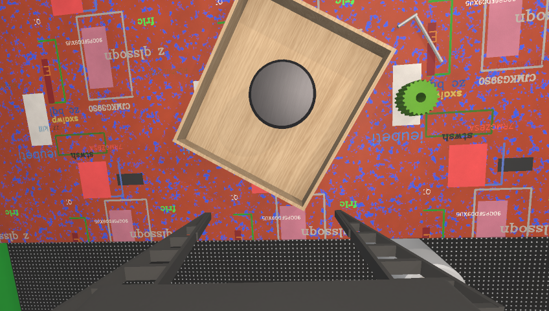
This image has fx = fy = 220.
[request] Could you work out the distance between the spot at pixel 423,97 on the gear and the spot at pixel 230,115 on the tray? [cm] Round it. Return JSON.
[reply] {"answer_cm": 25}
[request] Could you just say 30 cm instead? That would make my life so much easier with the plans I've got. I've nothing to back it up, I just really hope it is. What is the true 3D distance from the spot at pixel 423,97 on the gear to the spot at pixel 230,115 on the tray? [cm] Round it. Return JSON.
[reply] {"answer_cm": 25}
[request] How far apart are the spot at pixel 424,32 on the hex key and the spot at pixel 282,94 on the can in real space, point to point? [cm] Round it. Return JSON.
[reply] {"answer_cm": 20}
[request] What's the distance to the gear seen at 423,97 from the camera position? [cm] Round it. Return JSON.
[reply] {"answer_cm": 28}
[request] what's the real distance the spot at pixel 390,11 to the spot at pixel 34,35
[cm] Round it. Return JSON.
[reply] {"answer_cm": 51}
